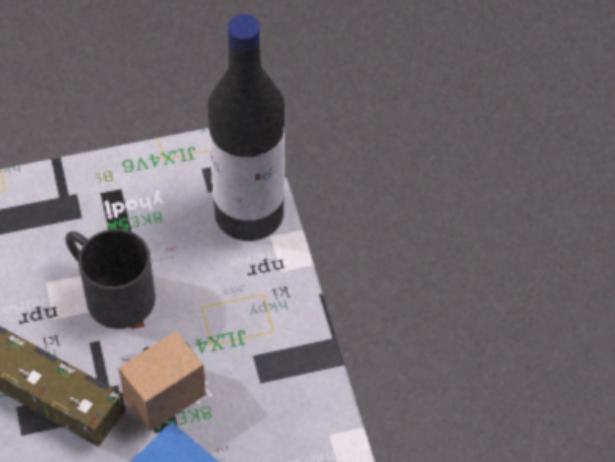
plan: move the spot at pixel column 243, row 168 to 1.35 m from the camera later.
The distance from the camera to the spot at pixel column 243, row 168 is 1.54 m.
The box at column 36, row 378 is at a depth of 1.51 m.
